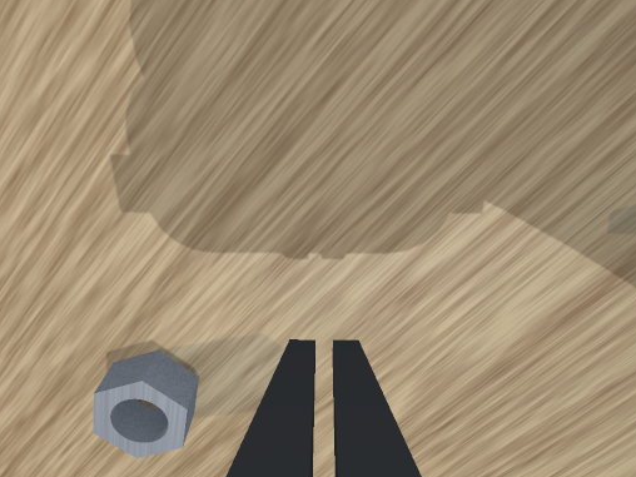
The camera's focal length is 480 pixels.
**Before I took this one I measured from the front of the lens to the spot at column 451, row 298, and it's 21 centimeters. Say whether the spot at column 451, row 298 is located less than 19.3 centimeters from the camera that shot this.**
No

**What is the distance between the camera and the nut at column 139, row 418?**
23 centimeters

